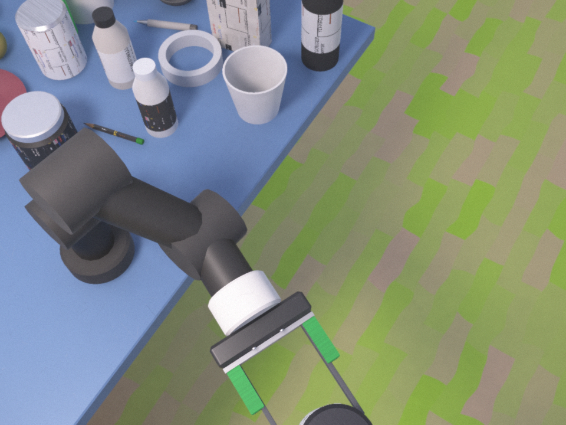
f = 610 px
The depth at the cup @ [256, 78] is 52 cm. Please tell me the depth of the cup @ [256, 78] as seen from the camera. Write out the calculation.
Depth ≈ 52.0 cm (from the question)
Answer: 52.0 cm
